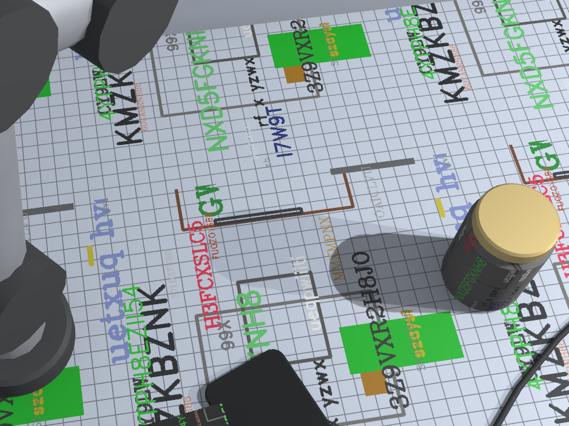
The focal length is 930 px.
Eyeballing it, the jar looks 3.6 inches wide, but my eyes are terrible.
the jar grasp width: 2.8 inches
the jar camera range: 28.8 inches
